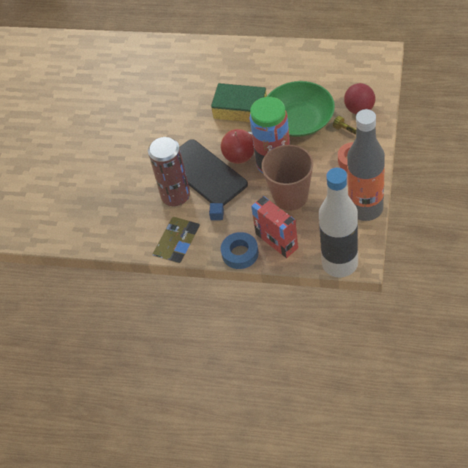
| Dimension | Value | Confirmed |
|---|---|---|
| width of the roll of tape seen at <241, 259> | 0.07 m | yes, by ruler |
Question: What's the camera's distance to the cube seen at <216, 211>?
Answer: 1.91 m

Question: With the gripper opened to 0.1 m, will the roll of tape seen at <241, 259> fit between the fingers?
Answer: Yes

